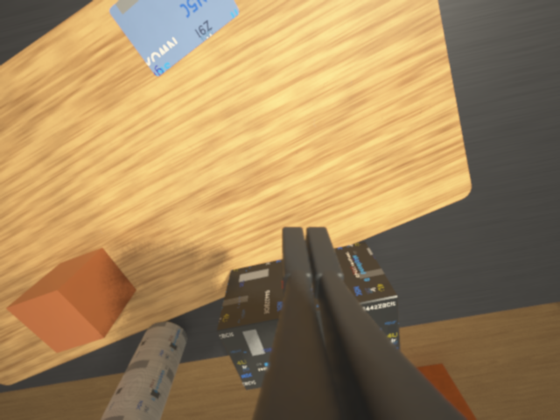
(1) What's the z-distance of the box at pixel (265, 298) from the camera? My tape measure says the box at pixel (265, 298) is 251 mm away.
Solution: 251 mm
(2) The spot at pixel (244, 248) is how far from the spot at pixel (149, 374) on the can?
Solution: About 165 mm
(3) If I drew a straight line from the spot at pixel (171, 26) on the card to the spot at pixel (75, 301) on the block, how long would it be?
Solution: About 254 mm
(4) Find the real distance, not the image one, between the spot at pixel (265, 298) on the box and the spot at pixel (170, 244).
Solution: About 125 mm
